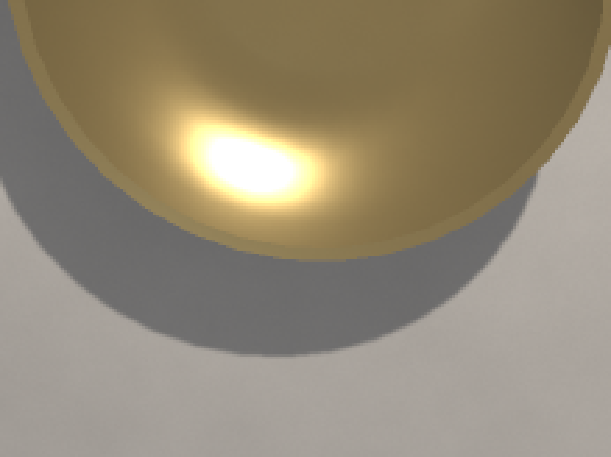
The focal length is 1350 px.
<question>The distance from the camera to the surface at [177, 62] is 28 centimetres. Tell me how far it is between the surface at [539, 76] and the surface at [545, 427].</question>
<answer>9 centimetres</answer>
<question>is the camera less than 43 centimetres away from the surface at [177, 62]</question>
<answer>yep</answer>
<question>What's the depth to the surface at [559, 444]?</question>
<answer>32 centimetres</answer>
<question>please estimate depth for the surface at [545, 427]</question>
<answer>32 centimetres</answer>
